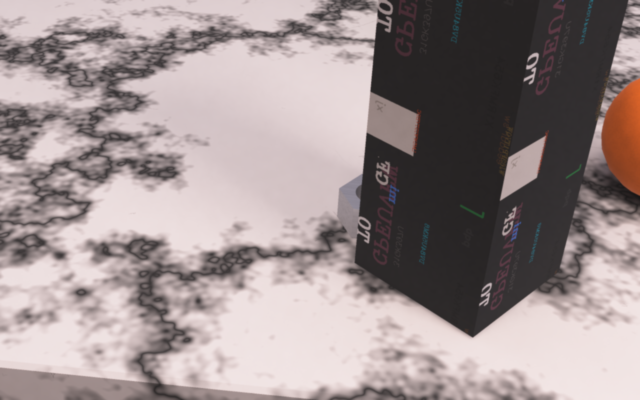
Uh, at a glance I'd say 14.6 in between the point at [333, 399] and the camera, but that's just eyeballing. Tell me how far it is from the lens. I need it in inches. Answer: 13.3 in.
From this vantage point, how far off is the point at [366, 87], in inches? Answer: 22 in.
